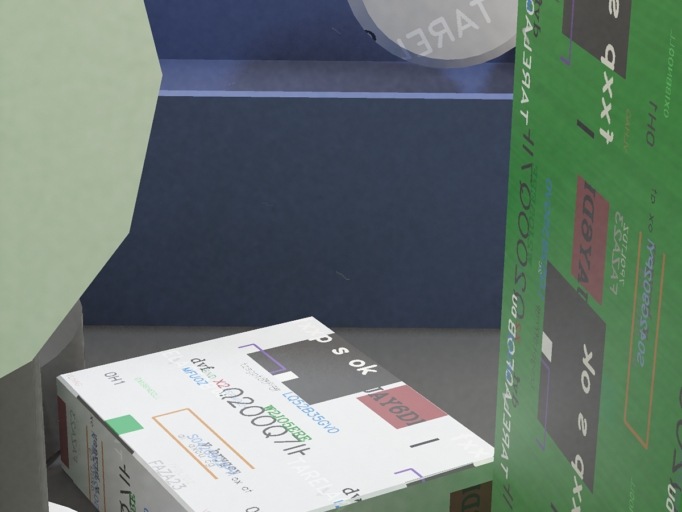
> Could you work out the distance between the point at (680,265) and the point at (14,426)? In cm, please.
Around 11.3cm, point to point.
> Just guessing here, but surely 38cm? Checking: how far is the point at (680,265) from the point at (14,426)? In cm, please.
roughly 11.3cm
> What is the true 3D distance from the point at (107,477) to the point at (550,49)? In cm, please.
It's about 16.3cm.
